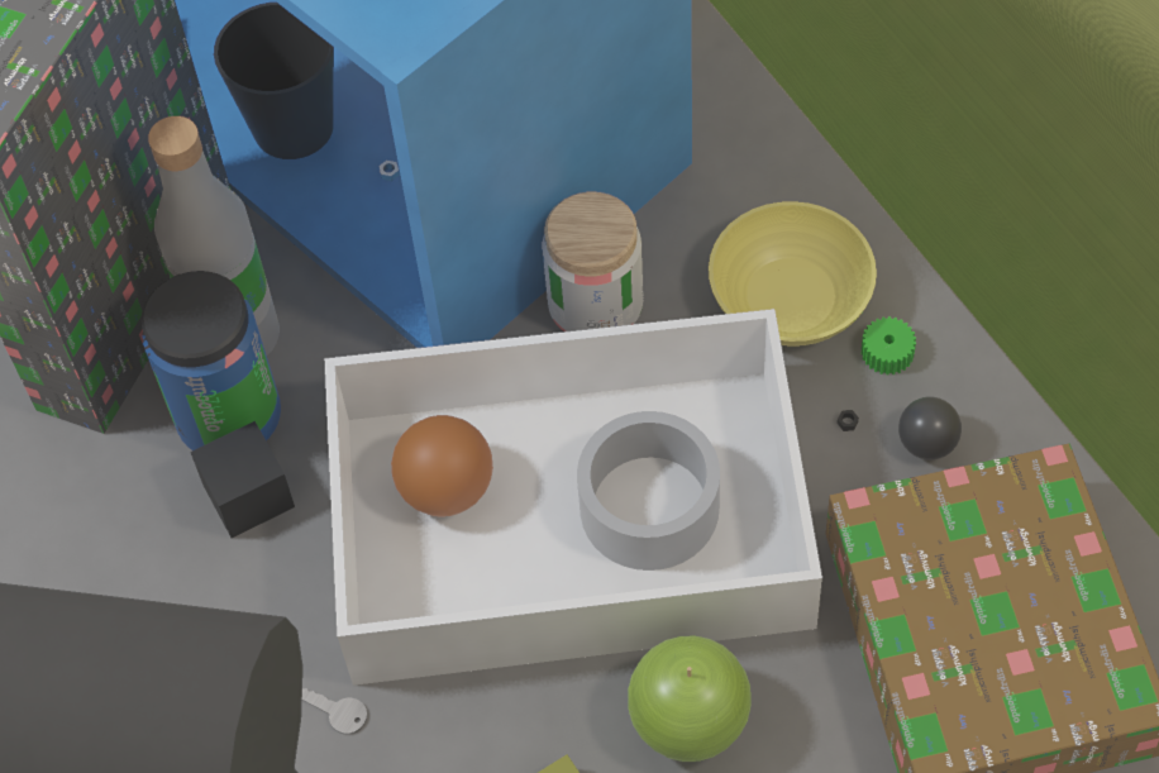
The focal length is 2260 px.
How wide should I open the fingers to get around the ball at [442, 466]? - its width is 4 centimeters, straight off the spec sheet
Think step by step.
True span ~ 4.0 cm, as given
There's nothing to calculate: the width is 4.0 cm.
